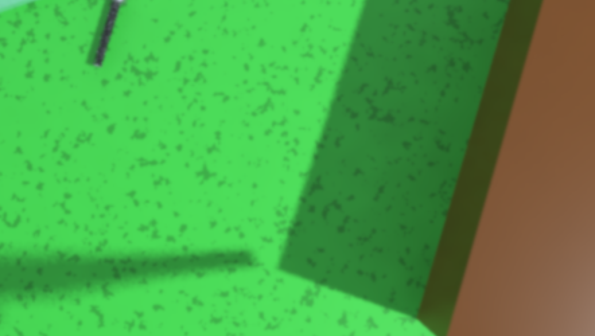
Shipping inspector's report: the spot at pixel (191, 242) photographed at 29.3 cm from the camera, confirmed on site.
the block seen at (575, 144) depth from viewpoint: 22.4 cm
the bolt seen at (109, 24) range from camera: 29.7 cm
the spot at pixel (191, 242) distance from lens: 29.3 cm
